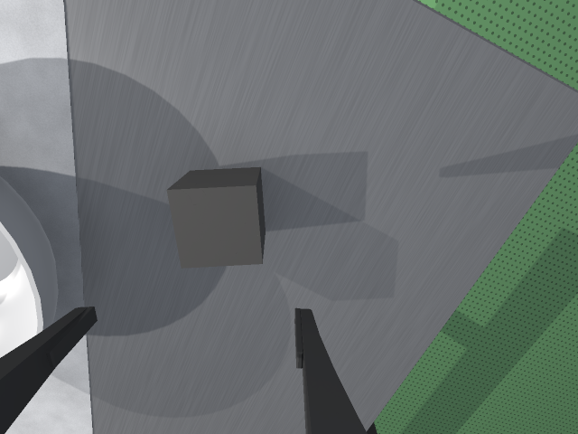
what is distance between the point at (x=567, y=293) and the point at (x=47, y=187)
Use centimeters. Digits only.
175.6

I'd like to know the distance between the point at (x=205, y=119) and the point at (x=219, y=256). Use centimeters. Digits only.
9

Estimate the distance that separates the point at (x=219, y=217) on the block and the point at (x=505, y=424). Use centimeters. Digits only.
208.4

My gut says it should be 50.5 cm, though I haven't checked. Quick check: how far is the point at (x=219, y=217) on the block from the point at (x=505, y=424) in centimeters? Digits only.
208.4

